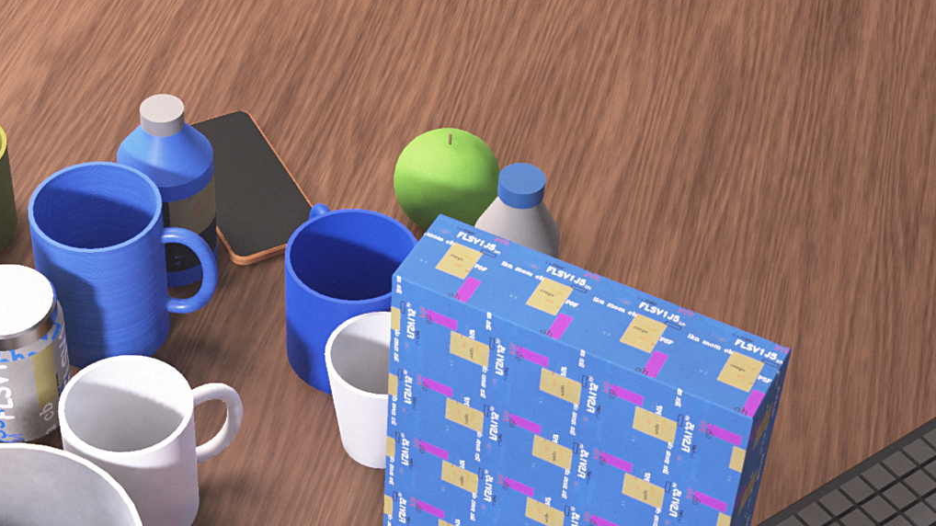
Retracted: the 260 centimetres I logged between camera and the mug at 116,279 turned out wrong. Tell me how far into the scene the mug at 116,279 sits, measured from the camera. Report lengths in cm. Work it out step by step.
Real size: about 9.8 cm
Edges: (52, 282), (192, 232)
Apparent size = sqrt((192 - 52)^2 + (282 - 232)^2) = 149 px
Focal length: about 2010 px
Distance = focal length * real size / apparent size = 2010 * 9.8 / 149 = 132.2 cm
